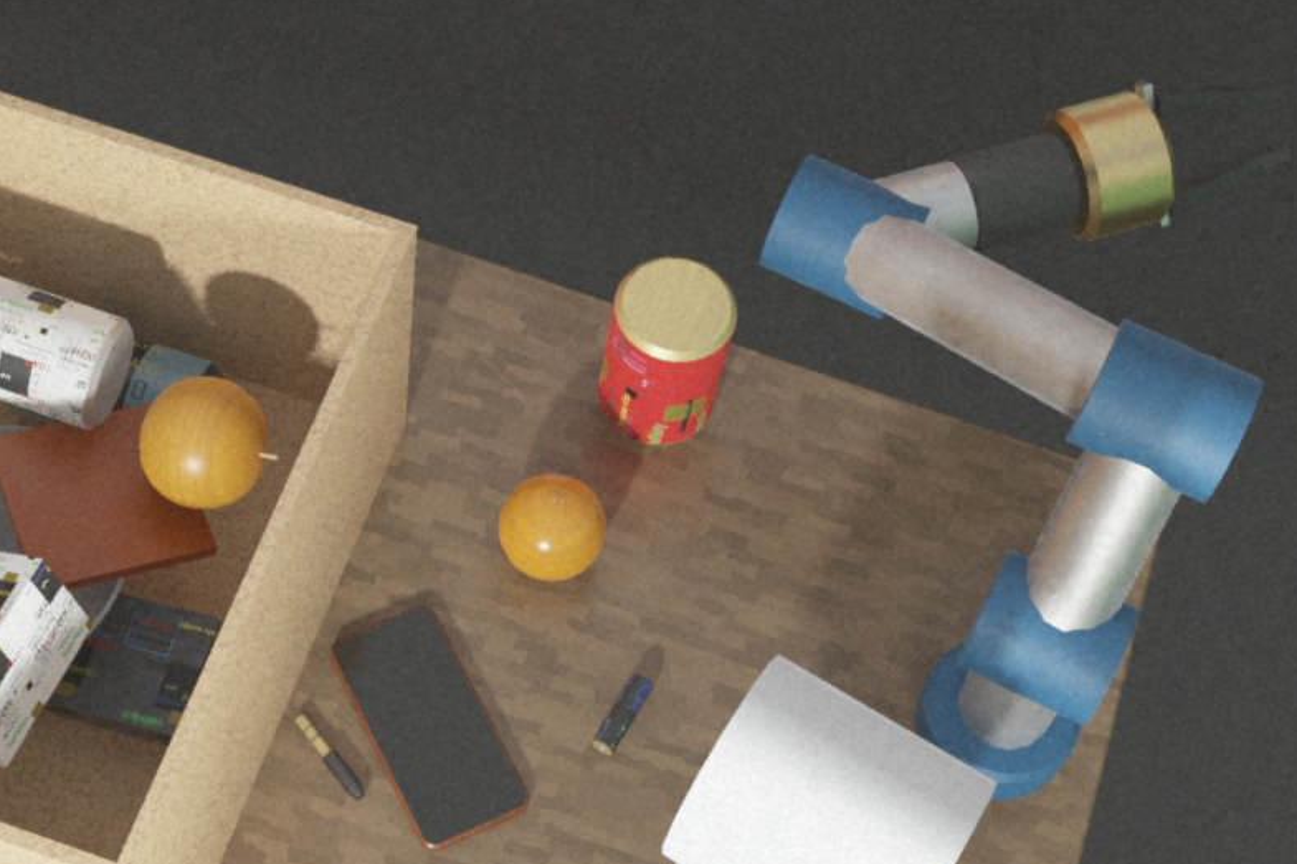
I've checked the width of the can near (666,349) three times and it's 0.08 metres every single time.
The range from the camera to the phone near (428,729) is 1.6 metres.
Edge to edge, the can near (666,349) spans 0.08 metres.
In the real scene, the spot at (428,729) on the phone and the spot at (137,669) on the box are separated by 0.2 metres, point to point.
